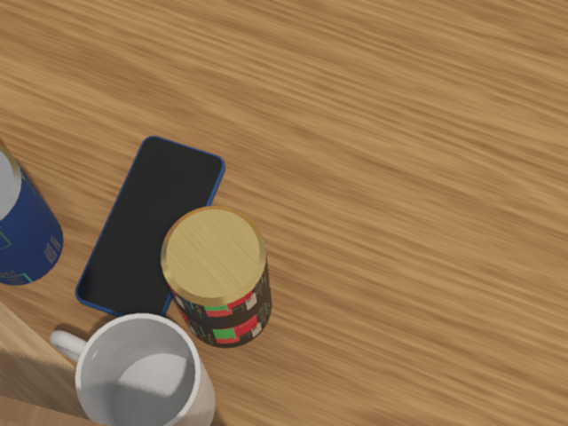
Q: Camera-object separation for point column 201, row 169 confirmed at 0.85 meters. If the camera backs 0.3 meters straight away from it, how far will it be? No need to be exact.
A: 1.15 meters.
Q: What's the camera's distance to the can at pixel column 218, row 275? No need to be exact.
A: Around 0.67 meters.
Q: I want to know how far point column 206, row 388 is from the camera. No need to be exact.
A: Around 0.71 meters.
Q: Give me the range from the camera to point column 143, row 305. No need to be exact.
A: Around 0.8 meters.
